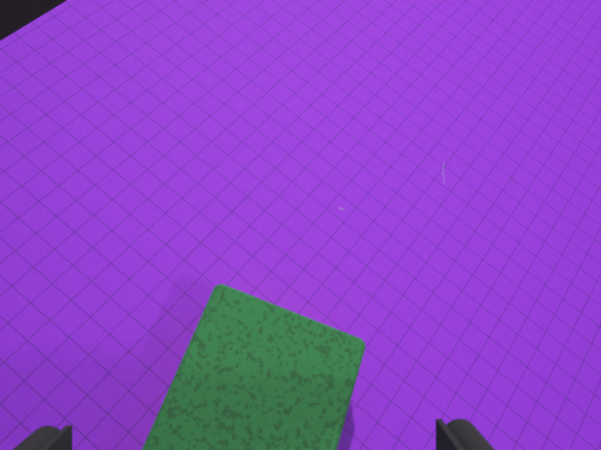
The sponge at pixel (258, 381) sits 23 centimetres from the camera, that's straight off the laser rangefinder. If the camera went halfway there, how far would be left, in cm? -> 11.5 centimetres
